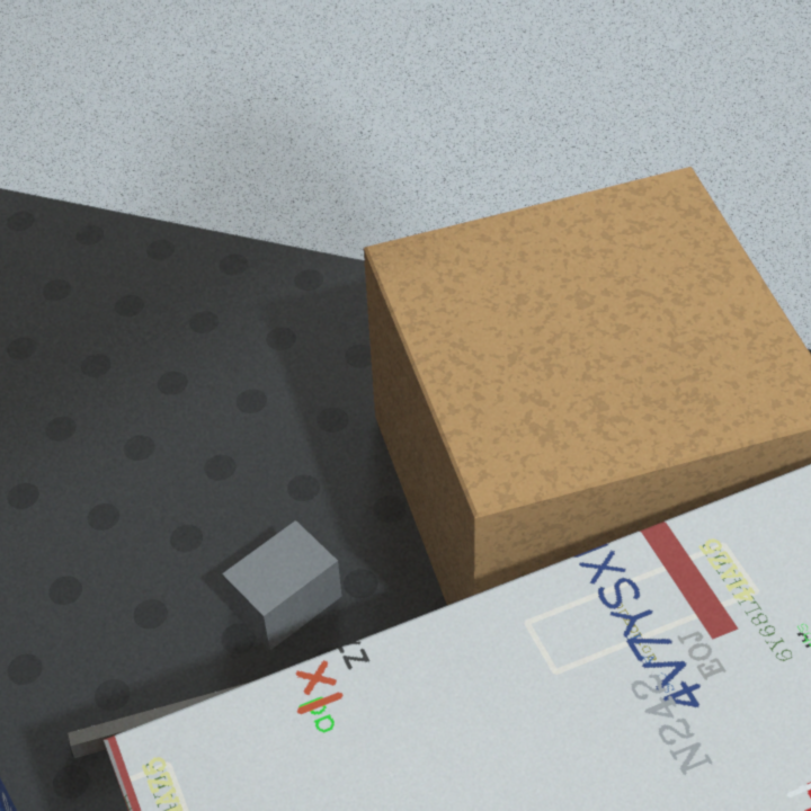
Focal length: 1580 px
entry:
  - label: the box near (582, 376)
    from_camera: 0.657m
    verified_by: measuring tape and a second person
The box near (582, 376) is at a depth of 0.657m.
